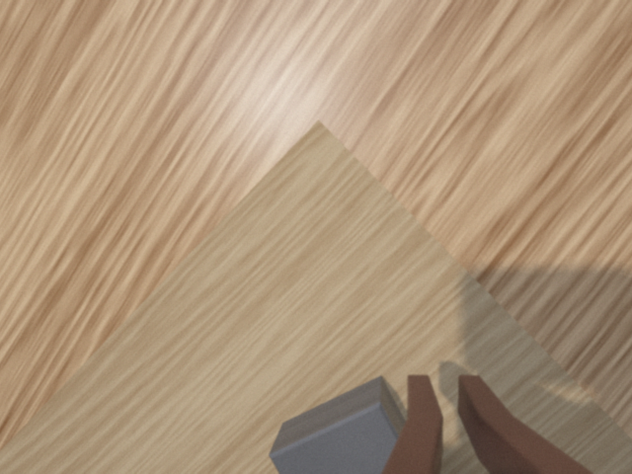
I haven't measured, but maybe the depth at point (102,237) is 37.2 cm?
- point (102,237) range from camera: 20.4 cm.
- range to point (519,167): 17.4 cm.
